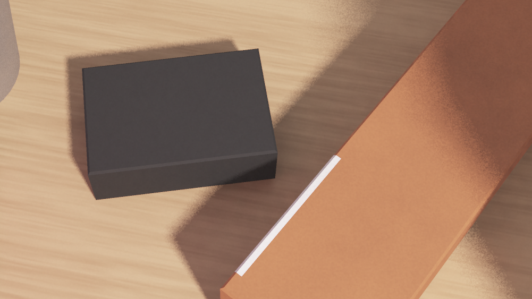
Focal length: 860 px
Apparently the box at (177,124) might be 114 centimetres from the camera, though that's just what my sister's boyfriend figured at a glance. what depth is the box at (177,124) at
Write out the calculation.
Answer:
Physical size ≈ 6.3 cm
Endpoints: (85, 134), (270, 112)
Size in the image = √((270 - 85)² + (134 - 112)²) = 186 px
Depth = focal length · physical size / size in the image = 860 · 6.3 / 186 = 29.1 cm
